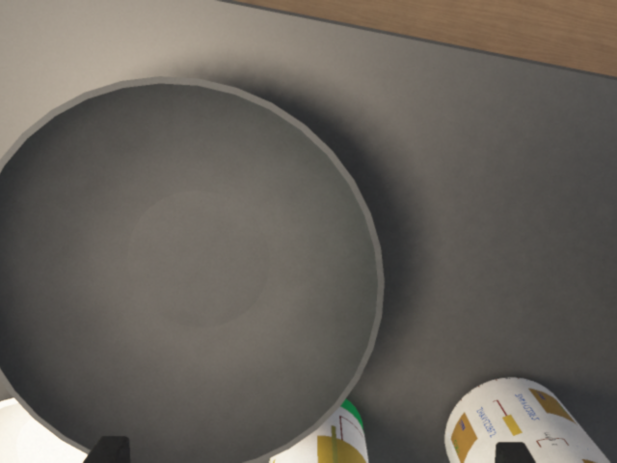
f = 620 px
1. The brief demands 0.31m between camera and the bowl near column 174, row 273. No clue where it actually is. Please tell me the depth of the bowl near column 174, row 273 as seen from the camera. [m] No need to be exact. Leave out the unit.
0.35
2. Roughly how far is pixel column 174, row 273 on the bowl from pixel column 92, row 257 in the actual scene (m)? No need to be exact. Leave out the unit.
0.04
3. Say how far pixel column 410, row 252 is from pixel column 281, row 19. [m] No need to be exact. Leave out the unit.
0.14
